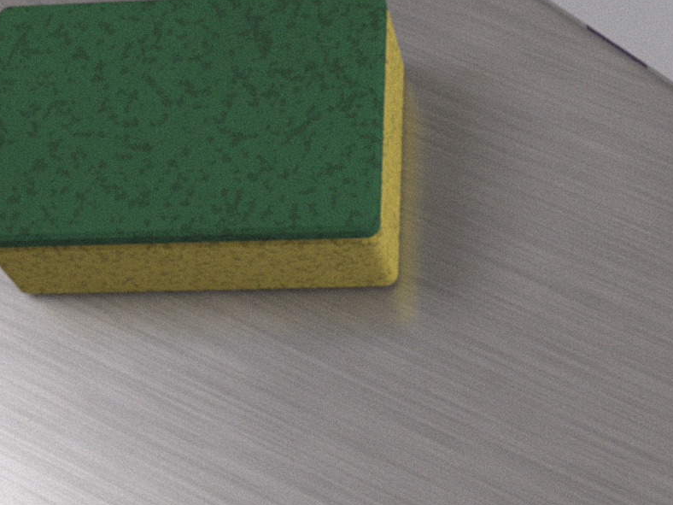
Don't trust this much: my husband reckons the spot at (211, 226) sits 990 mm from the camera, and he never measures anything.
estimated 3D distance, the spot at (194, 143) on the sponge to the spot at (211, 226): 20 mm
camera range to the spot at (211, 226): 406 mm
